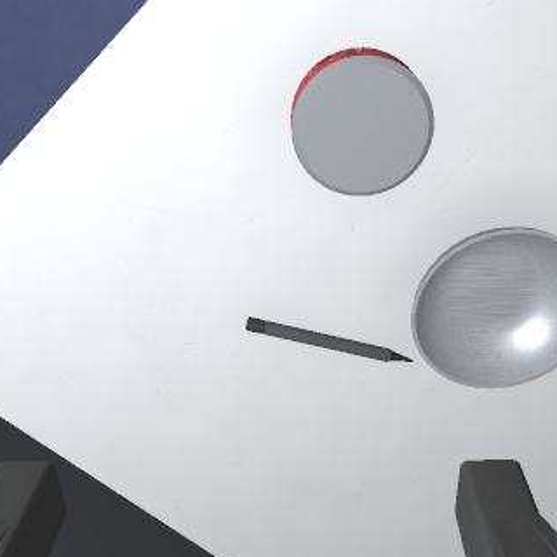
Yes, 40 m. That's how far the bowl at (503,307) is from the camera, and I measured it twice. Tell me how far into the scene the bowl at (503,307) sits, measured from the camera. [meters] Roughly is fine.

About 0.47 m, going by the photo. Is 40 m a typo?

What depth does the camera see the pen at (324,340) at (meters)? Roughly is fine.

0.48 m

